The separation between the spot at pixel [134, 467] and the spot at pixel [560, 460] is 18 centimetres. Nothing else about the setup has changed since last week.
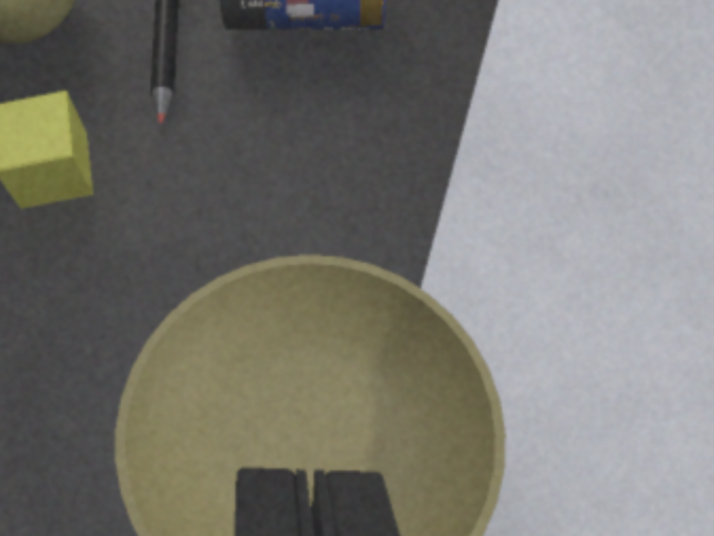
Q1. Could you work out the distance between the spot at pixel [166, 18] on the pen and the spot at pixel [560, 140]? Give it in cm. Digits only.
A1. 21.1

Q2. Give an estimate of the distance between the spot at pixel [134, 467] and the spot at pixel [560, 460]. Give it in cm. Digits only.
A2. 18

